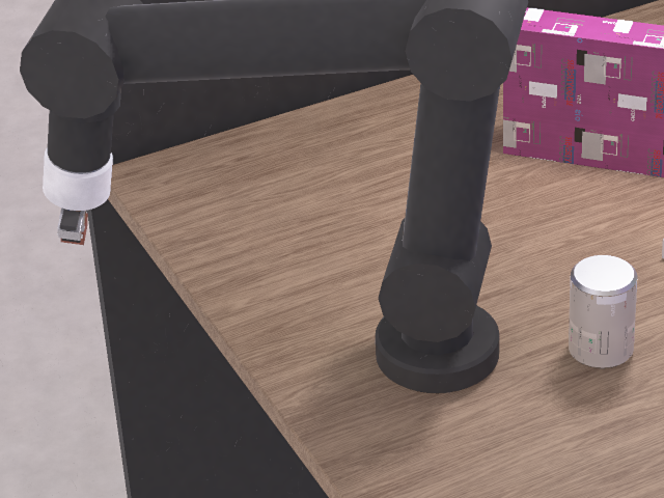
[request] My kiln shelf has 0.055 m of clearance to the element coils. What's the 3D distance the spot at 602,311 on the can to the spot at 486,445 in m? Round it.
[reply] 0.2 m.
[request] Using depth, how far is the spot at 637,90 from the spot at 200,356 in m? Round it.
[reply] 0.8 m.
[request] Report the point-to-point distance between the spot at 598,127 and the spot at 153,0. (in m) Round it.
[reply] 0.6 m.
